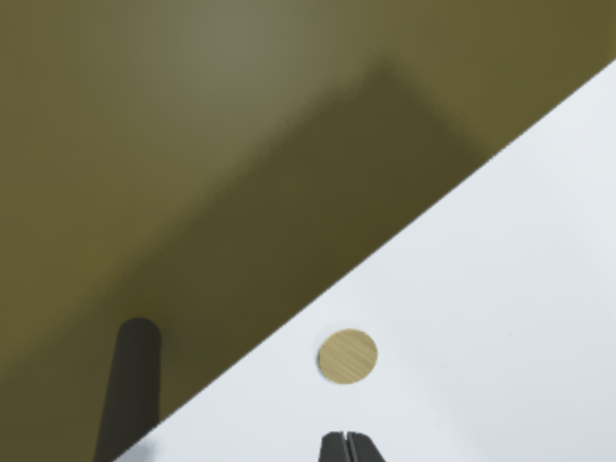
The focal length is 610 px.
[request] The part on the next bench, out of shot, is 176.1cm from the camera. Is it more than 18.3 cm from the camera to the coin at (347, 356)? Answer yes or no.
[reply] yes
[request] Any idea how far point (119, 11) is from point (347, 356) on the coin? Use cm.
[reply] Looks like 97.5 cm.
